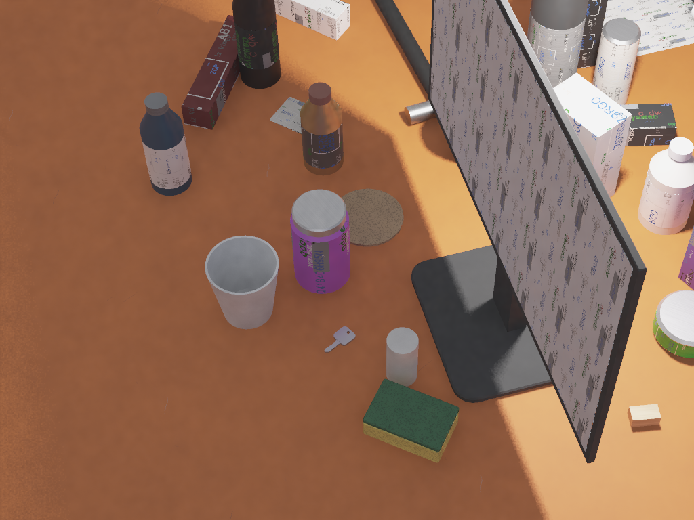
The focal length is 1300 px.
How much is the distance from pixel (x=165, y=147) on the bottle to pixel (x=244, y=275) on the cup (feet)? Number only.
0.7

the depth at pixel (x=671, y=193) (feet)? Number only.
5.5

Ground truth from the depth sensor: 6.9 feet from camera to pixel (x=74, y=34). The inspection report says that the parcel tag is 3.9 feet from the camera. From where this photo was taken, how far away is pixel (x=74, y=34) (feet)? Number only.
6.9

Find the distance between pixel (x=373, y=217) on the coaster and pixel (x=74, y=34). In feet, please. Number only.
2

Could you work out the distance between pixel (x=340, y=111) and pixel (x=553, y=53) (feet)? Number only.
1.1

